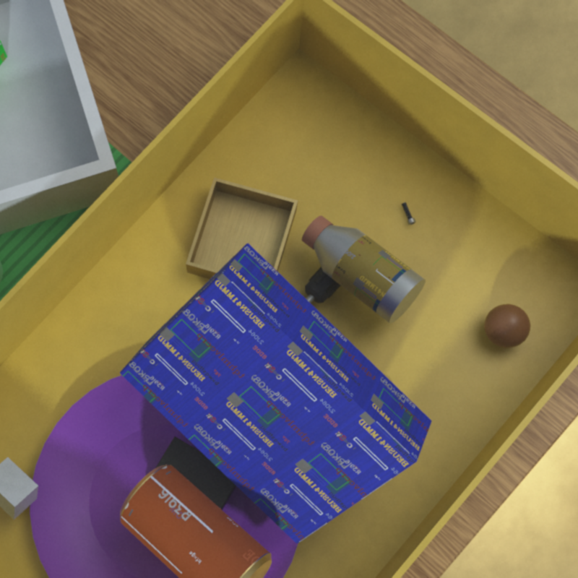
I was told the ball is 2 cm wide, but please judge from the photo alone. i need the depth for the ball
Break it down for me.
Actual size ~ 4.0 cm
Opposite edges: (484, 326), (529, 326)
Apparent size = 529 - 484 = 45 px
Focal length ~ 1090 px
Distance from the camera = focal length * actual size / apparent size = 1090 * 4.0 / 45 = 96.9 cm
